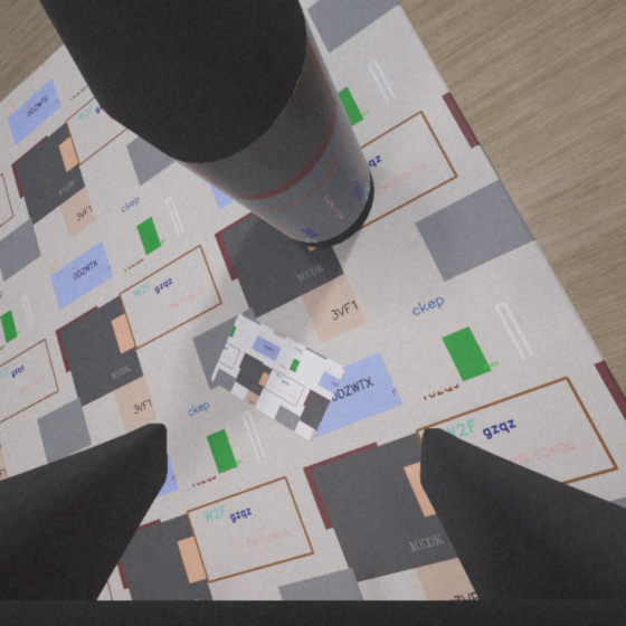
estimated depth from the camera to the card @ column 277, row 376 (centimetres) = 24.7
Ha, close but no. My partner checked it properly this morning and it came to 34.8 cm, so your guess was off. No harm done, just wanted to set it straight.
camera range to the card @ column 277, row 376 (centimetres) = 34.8
